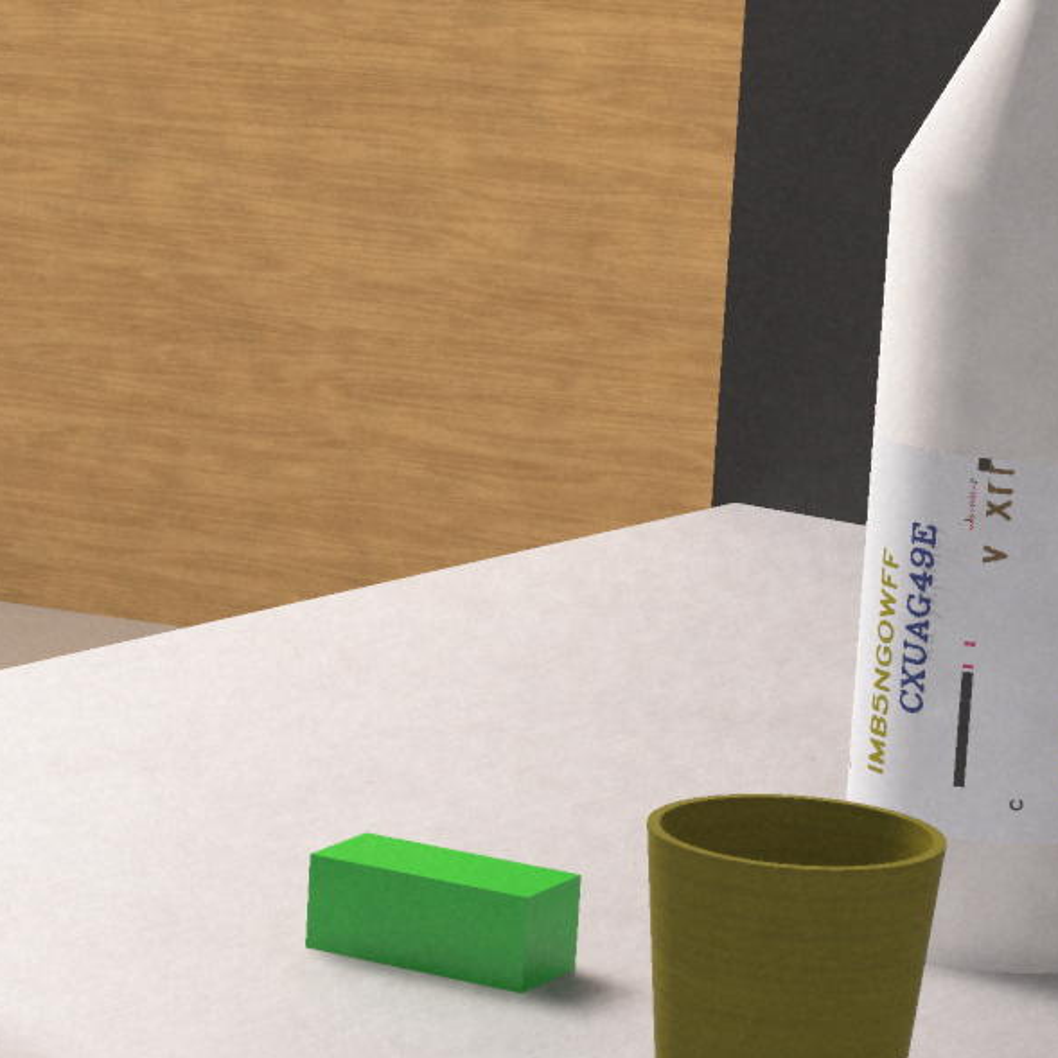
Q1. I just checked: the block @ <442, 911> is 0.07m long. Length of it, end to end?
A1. 0.07m

